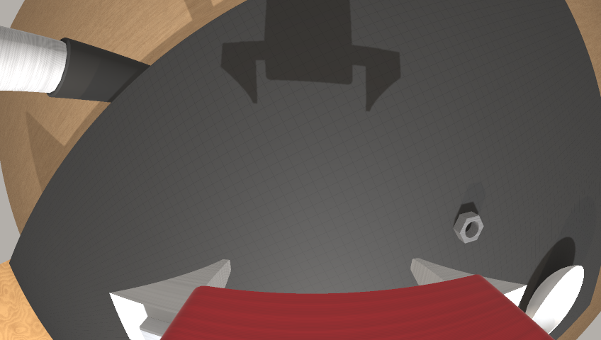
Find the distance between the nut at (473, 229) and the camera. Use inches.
approximately 7.3 inches

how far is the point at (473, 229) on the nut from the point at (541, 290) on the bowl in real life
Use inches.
approximately 7.4 inches

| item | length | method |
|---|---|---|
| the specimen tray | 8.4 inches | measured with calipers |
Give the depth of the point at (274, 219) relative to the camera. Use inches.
approximately 8.1 inches

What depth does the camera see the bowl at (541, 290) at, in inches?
approximately 6.8 inches

